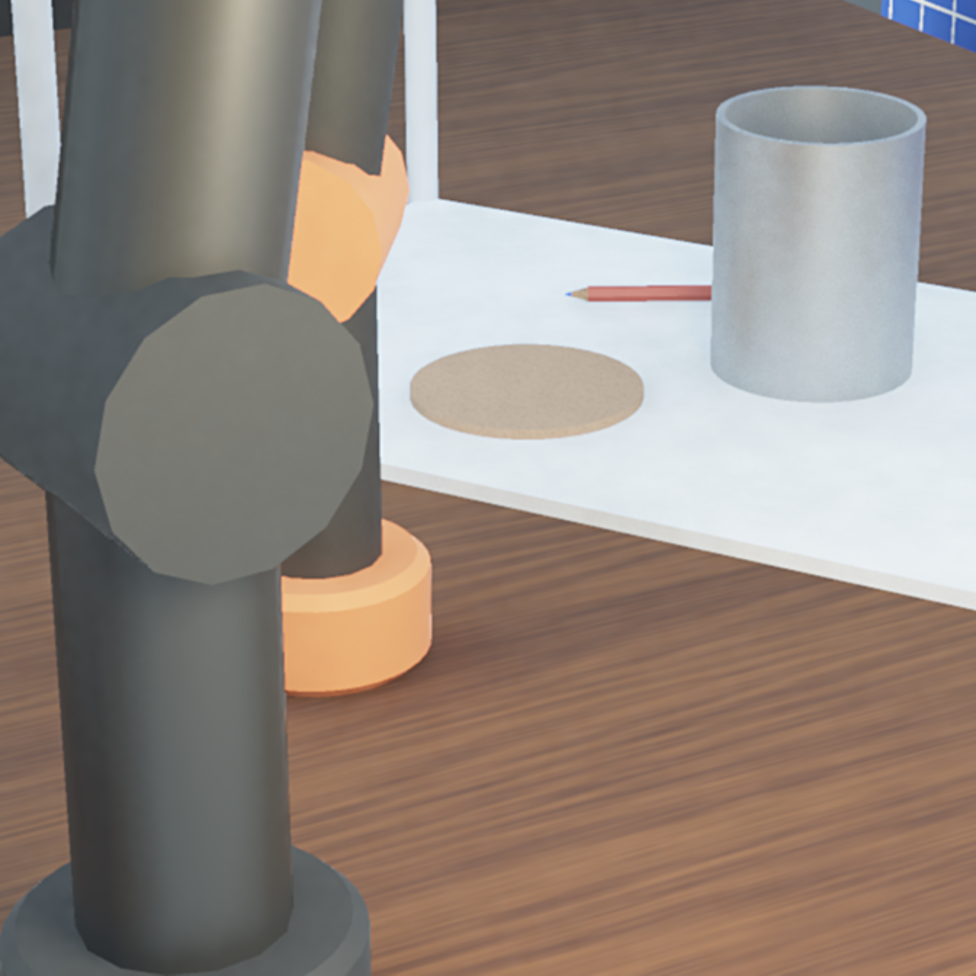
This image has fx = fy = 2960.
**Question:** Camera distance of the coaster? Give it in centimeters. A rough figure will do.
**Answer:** approx. 113 cm

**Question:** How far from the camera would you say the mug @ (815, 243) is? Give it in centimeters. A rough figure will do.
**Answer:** approx. 111 cm

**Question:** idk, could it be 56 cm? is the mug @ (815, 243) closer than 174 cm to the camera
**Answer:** yes

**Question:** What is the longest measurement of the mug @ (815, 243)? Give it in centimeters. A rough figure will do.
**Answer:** approx. 13 cm

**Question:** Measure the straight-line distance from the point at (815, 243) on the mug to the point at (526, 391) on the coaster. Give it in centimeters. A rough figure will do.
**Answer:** approx. 12 cm

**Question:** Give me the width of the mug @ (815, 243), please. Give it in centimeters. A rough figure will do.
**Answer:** approx. 8 cm

